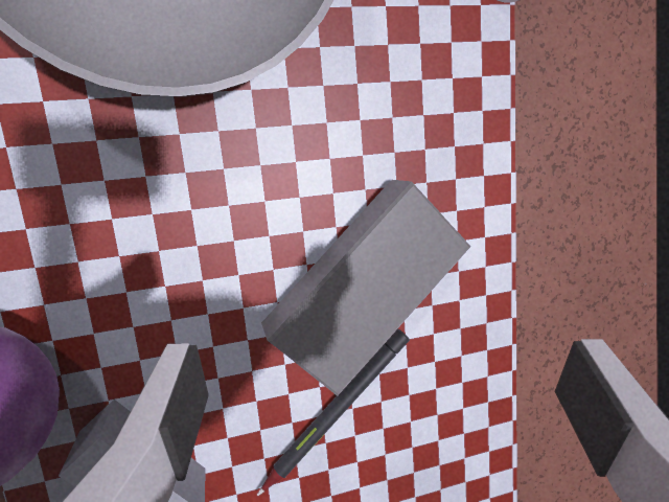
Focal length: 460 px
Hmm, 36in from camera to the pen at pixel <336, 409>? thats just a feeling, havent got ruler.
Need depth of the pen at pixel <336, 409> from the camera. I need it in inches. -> 9.7
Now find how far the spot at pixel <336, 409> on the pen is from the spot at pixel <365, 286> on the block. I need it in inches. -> 3
